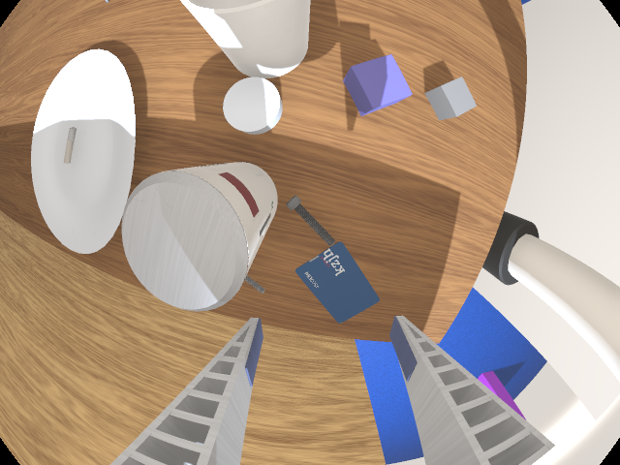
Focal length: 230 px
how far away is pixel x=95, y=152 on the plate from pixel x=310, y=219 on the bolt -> Around 25.7 centimetres.
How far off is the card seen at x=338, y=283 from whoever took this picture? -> Around 22.9 centimetres.
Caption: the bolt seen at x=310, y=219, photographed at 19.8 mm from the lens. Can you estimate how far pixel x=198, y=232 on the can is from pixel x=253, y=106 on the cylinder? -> Around 12.1 centimetres.
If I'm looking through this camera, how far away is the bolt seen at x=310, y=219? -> I think there's been a mix-up: it looks like 19.8 centimetres, not 19.8 mm.
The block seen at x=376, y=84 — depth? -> Around 13.9 centimetres.
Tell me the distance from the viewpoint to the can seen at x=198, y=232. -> Around 8.2 centimetres.
